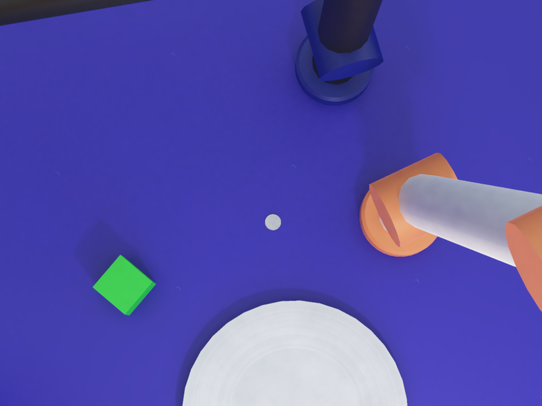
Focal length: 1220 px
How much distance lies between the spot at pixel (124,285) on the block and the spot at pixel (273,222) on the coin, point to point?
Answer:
20 centimetres
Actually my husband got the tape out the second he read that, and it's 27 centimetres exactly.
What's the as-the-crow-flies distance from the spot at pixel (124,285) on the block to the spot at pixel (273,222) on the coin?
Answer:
27 centimetres
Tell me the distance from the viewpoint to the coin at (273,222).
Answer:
202 centimetres
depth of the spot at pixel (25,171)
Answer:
203 centimetres
